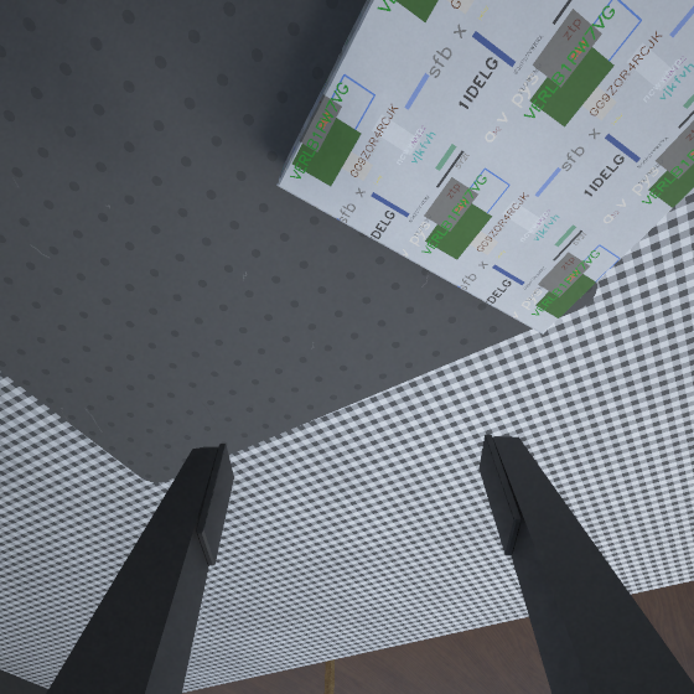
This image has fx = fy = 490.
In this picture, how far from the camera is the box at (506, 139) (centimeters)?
17.5
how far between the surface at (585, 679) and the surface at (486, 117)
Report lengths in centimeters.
16.2
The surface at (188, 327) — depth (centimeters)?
25.7
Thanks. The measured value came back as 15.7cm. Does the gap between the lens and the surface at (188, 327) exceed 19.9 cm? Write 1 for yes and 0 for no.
0
